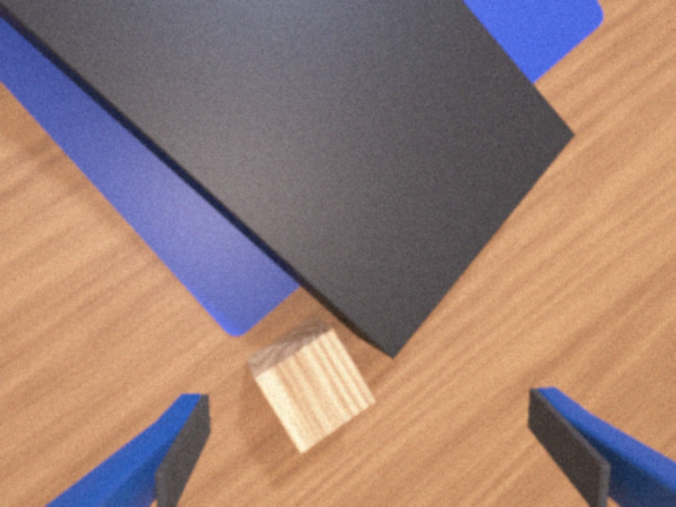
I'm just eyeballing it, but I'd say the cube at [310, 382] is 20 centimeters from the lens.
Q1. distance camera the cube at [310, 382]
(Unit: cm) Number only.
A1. 23.5

